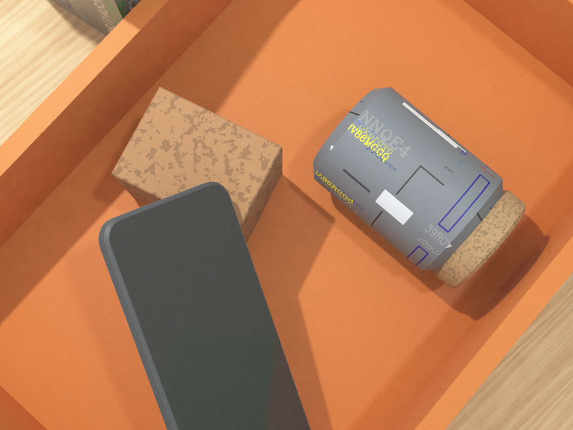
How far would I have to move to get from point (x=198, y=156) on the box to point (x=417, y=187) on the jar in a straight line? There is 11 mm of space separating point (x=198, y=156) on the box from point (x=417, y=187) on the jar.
Roughly 11.4 cm. The 11 mm figure must have the wrong number or unit.
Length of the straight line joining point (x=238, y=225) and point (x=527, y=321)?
15.1 cm
